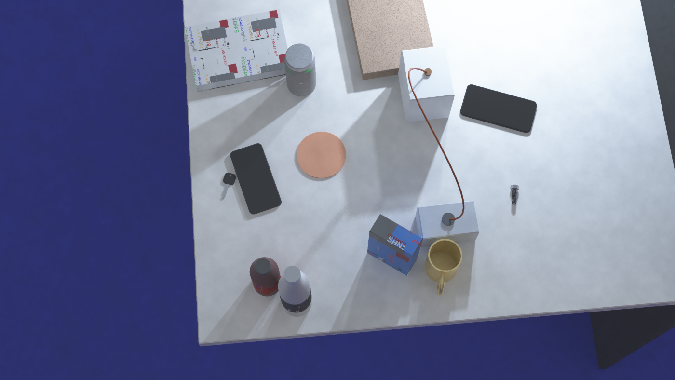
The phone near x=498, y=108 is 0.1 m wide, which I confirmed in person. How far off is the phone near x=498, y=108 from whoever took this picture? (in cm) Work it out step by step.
True size = 10.0 cm (as stated)
Endpoints: (494, 124), (502, 92)
Size in the image = √((502 − 494)² + (124 − 92)²) = 33 px
Focal length ≈ 1040 px
Depth = focal length × true size / size in the image = 1040 × 10.0 / 33 = 315.2 cm
